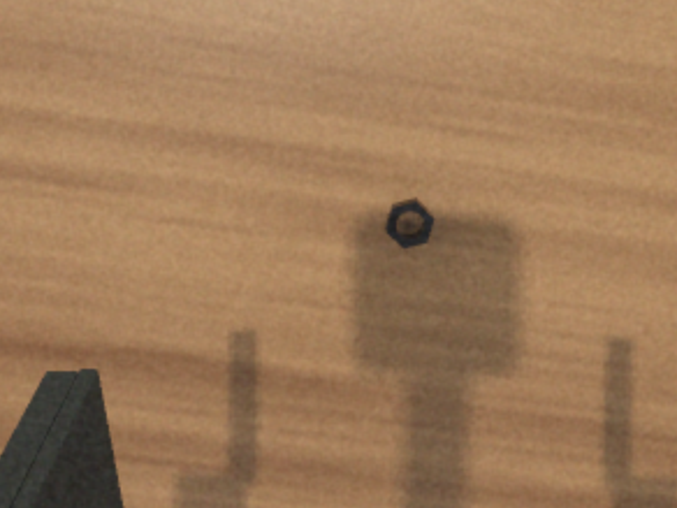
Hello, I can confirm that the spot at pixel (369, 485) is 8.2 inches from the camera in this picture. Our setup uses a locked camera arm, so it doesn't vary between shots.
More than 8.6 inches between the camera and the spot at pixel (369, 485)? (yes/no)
No
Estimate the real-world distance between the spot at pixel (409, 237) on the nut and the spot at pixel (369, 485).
2.1 inches
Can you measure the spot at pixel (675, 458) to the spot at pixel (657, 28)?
3.5 inches
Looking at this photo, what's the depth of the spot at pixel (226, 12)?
7.3 inches
